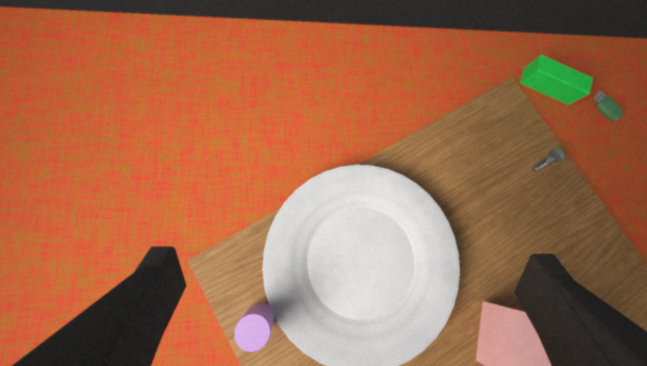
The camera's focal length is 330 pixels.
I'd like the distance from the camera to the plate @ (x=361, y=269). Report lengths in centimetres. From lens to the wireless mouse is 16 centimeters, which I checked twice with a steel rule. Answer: 30.3
